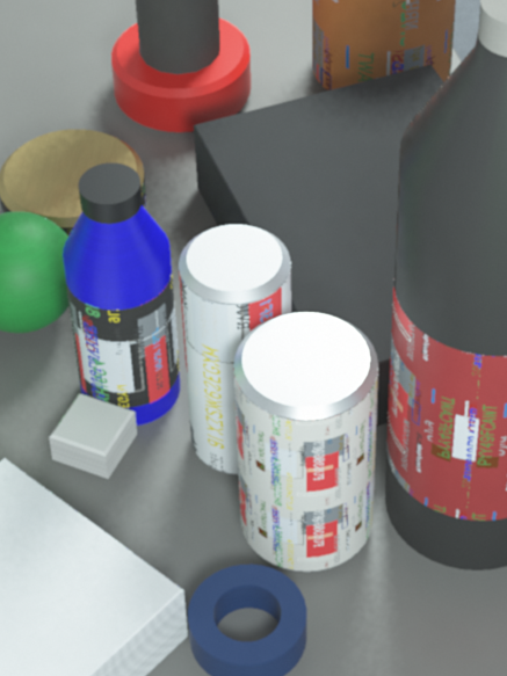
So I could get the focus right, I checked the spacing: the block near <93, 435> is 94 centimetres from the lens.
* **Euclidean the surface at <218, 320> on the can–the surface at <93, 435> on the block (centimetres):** 11.9
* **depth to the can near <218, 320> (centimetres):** 86
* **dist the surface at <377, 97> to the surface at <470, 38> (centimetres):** 157.2
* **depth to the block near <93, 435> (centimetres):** 94
